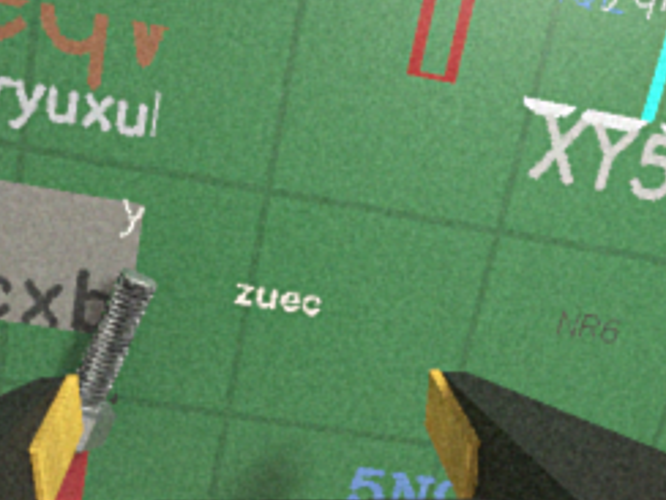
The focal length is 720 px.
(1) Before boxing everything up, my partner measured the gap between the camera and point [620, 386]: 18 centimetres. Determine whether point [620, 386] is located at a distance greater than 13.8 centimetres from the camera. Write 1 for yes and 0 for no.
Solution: 1
